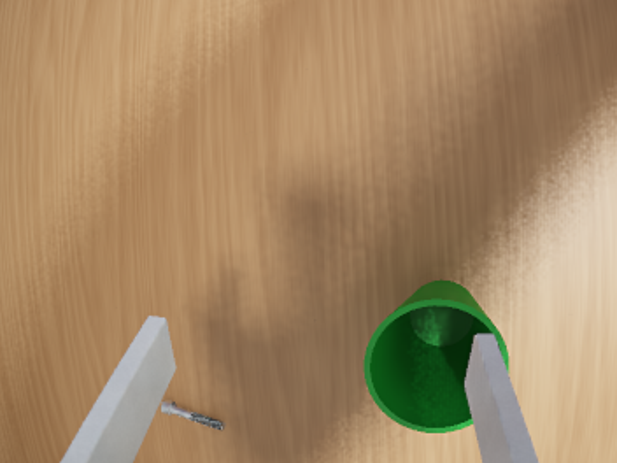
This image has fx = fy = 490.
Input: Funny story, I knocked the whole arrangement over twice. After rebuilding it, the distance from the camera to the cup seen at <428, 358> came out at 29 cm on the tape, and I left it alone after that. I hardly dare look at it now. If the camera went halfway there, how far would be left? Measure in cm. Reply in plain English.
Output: Going by the figure you gave, it's 14.5 cm.
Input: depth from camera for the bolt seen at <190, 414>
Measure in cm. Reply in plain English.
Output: The depth is 36.3 cm.
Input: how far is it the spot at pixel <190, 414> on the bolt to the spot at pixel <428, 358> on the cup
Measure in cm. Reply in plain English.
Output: I get 19.3 cm.
